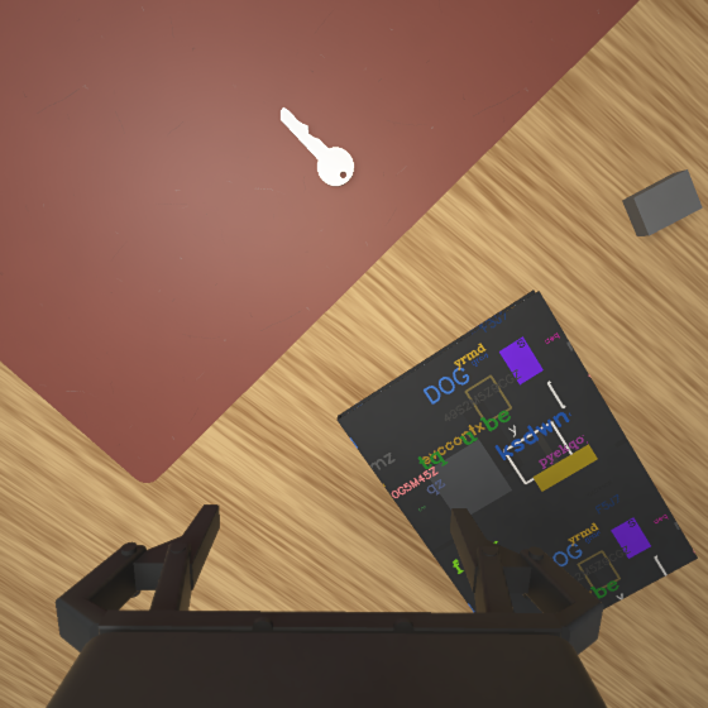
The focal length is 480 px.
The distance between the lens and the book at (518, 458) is 11.6 inches.
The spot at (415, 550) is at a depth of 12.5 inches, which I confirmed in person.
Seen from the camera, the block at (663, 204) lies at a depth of 10.3 inches.
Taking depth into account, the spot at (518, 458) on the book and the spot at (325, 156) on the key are 8.3 inches apart.
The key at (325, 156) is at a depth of 10.5 inches.
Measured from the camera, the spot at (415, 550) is 12.5 inches away.
